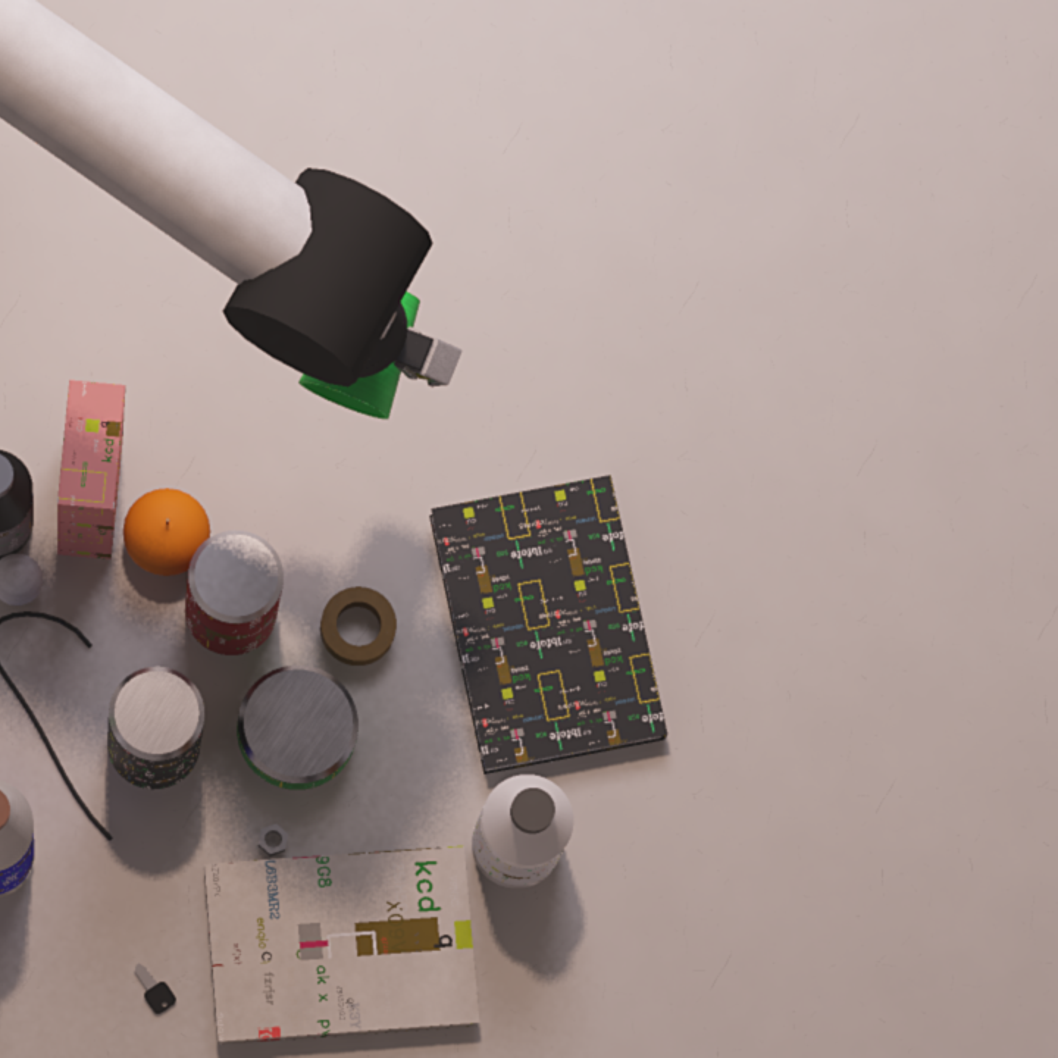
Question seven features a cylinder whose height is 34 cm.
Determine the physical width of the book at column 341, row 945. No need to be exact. 13 cm.
